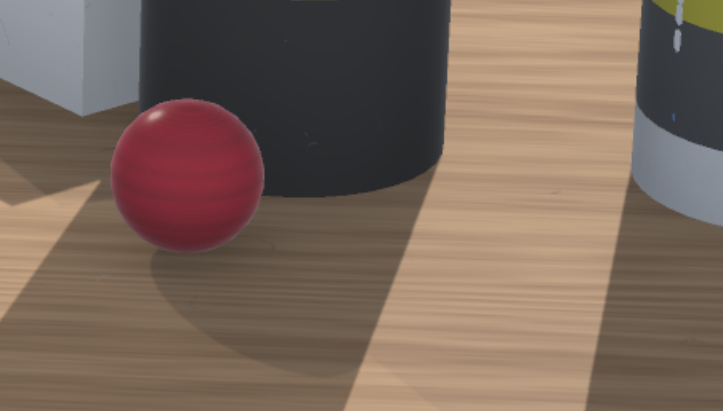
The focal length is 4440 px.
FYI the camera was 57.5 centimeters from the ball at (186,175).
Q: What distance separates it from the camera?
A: 57.5 centimeters
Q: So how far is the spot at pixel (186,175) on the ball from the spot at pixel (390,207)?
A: About 4 centimeters
